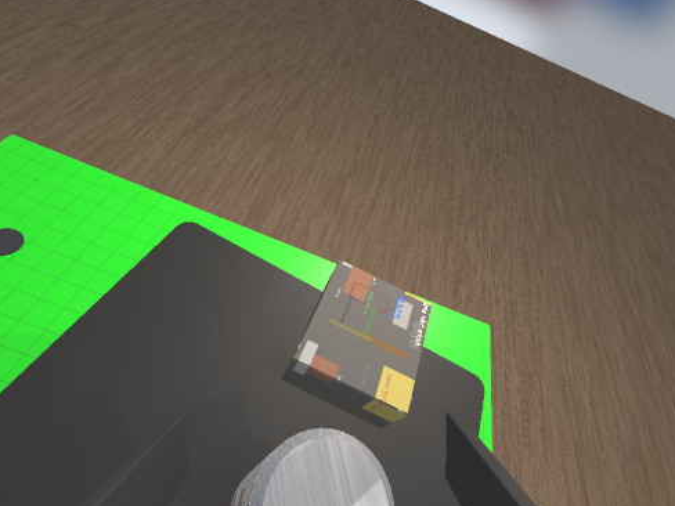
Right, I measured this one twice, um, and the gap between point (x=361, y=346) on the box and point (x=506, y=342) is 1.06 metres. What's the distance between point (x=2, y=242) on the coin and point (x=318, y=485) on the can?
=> 0.224 metres
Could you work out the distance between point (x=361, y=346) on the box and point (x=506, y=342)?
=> 1.06 metres
